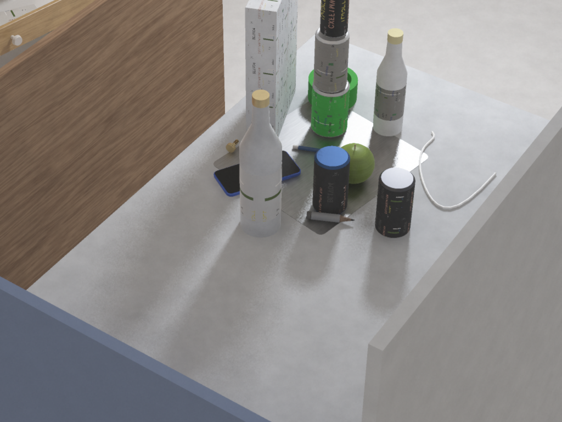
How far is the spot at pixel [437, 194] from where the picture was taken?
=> 2.46 metres
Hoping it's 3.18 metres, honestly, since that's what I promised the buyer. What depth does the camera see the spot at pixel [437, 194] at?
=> 2.46 metres
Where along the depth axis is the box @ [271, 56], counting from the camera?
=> 2.41 metres
